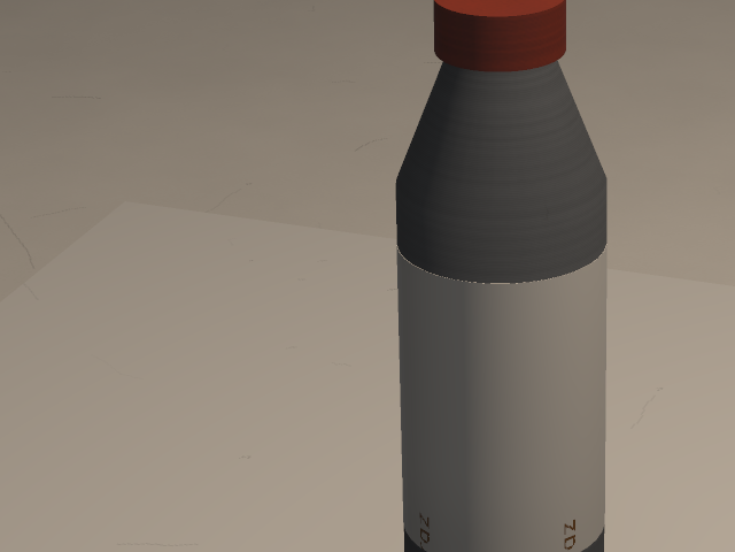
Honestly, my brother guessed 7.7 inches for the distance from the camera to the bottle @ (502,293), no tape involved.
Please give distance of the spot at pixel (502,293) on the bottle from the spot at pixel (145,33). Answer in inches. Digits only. 18.2
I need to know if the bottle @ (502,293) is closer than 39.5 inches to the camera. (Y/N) Y
